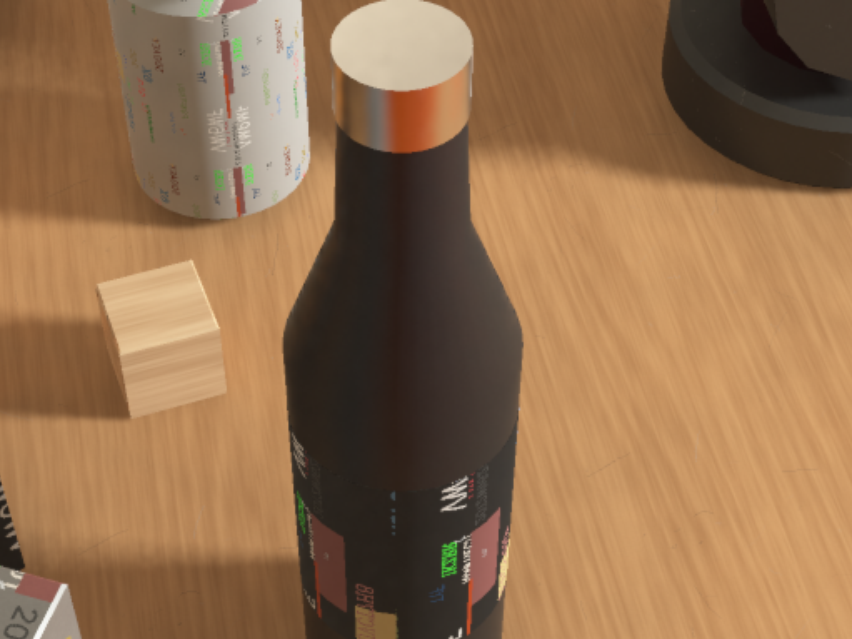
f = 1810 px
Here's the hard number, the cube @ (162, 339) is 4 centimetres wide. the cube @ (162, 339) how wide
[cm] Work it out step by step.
Actual size ≈ 4.0 cm (given)
There's nothing to calculate: the width is 4.0 cm.
